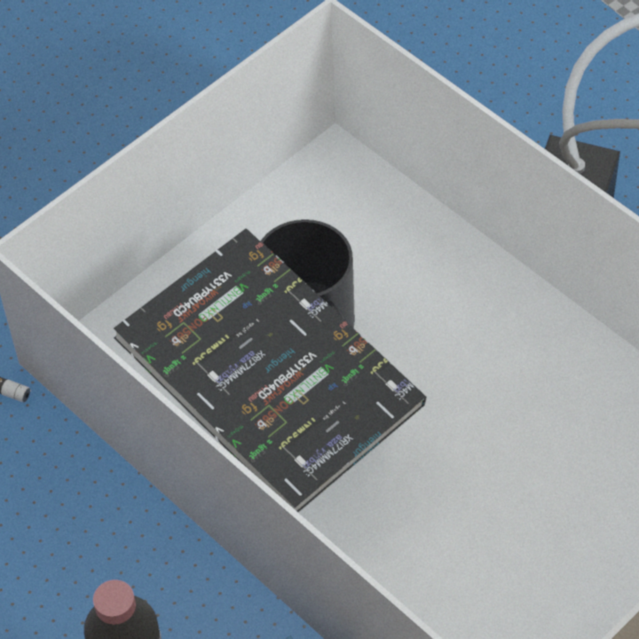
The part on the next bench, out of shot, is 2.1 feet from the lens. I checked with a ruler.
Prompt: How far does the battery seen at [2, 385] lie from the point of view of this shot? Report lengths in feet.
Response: 5.8

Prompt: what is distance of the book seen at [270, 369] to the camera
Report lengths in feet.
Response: 5.4

